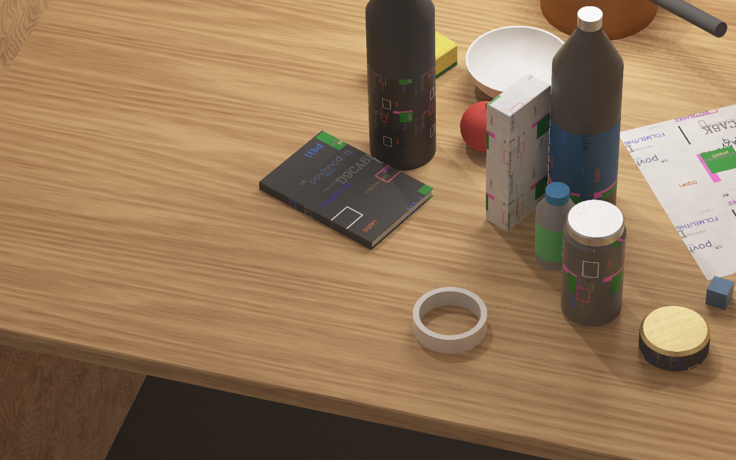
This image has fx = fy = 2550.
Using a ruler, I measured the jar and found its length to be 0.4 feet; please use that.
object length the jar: 0.4 feet
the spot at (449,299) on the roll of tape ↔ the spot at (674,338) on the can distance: 0.7 feet
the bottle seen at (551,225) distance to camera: 7.8 feet
